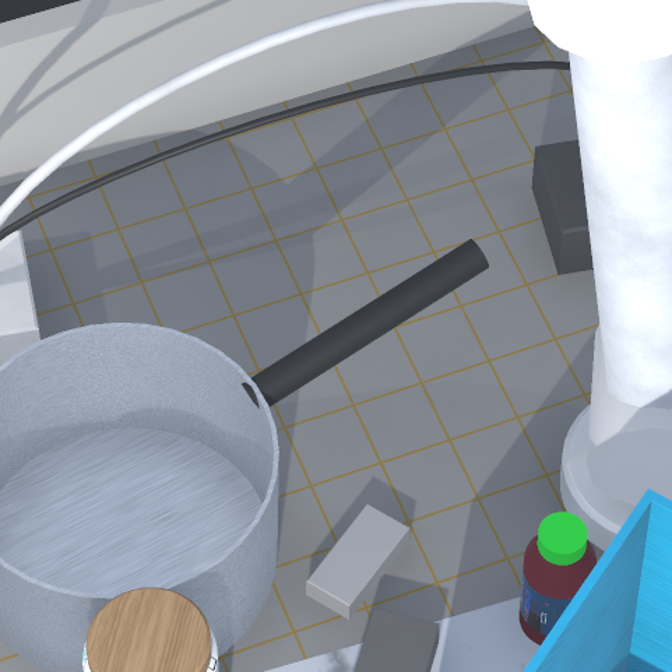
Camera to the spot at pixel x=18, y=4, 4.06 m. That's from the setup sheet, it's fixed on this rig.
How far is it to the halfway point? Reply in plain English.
Going by the figure you gave, it's 2.03 m.
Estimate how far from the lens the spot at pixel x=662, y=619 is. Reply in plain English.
The camera is 2.31 m from the spot at pixel x=662, y=619.
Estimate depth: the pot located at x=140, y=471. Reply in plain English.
That's 2.53 m.
